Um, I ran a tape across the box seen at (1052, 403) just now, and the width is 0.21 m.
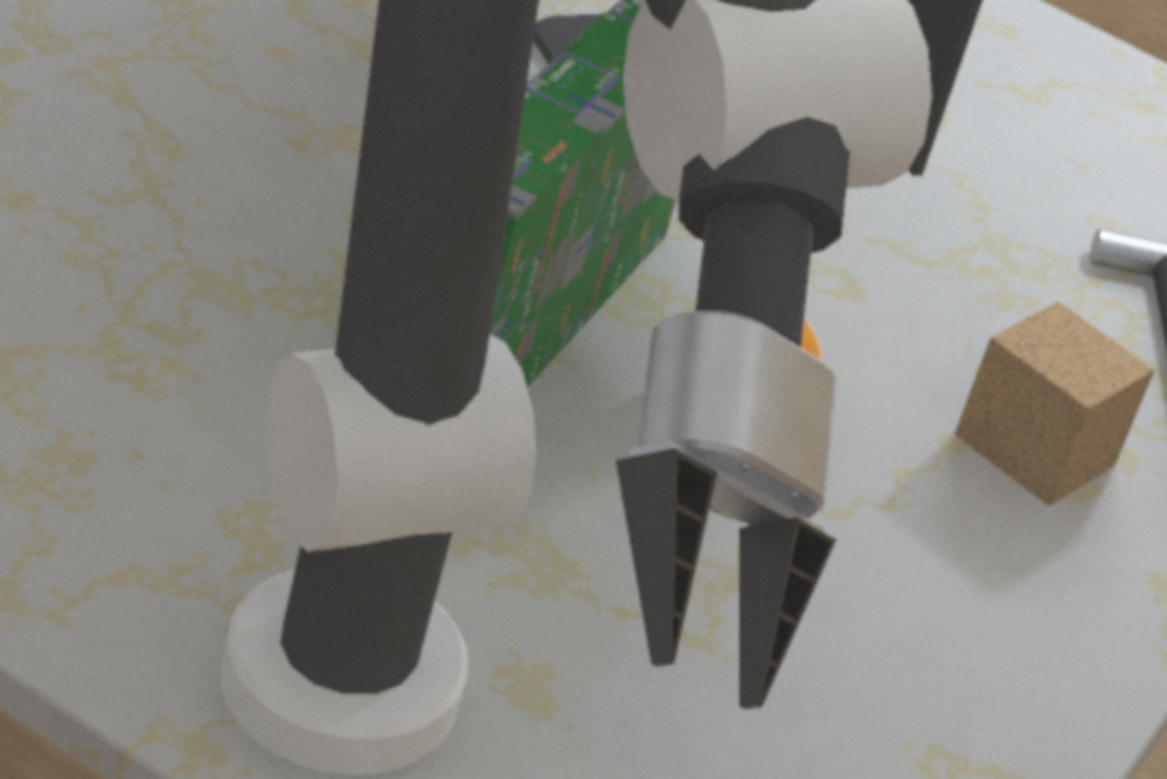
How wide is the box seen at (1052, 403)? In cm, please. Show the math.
Actual size = 21.0 cm (as stated)
Answer: 21.0 cm
